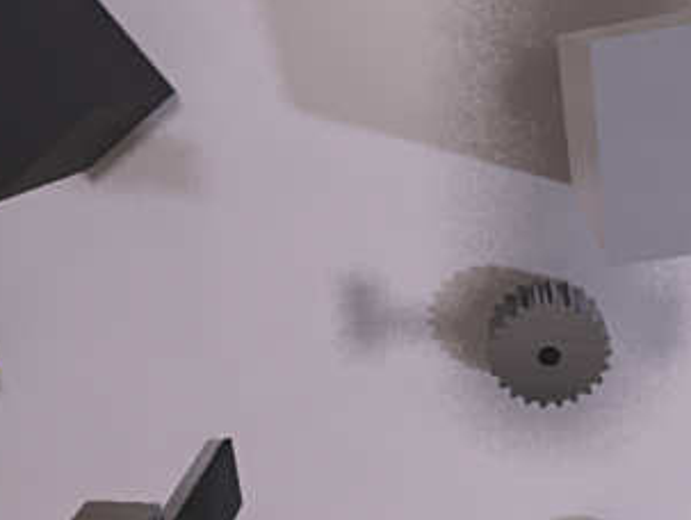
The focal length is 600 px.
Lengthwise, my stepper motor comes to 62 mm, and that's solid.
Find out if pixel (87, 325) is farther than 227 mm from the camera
Yes.

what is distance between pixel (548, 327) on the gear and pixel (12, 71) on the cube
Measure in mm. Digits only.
203

